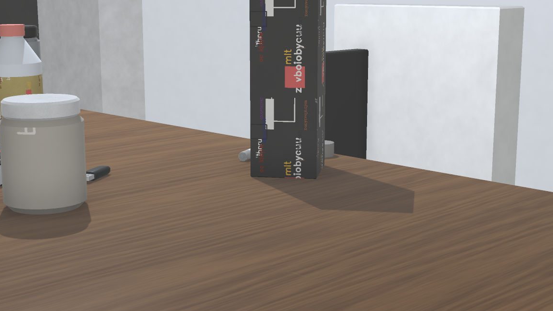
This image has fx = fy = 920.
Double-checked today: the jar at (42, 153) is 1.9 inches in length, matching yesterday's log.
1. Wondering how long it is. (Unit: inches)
It's 1.9 inches long.
